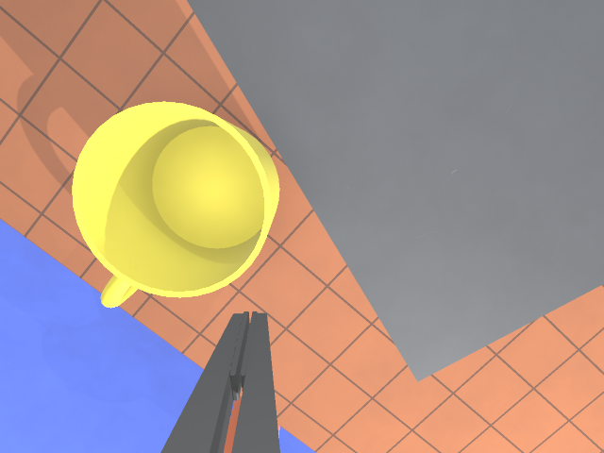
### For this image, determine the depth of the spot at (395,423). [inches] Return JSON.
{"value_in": 10.8}

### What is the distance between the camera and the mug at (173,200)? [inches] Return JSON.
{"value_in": 9}

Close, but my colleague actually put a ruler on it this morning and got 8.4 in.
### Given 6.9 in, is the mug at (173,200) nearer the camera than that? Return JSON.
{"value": false}

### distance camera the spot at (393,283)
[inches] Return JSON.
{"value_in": 9.1}

